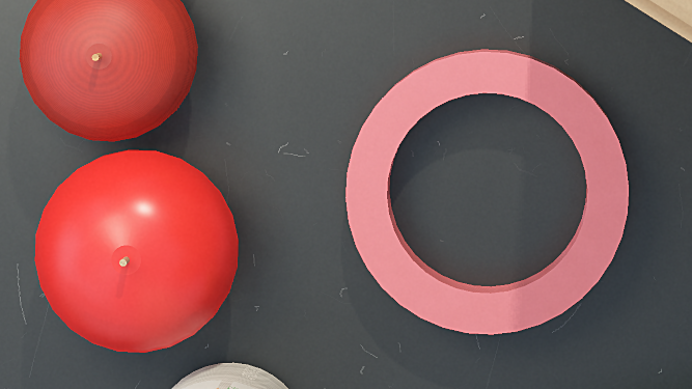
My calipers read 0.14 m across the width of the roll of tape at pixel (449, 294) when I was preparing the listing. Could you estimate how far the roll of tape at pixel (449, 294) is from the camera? The roll of tape at pixel (449, 294) sits 1.74 m from the camera.
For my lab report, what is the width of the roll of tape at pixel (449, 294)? The roll of tape at pixel (449, 294) has a width of 0.14 m.
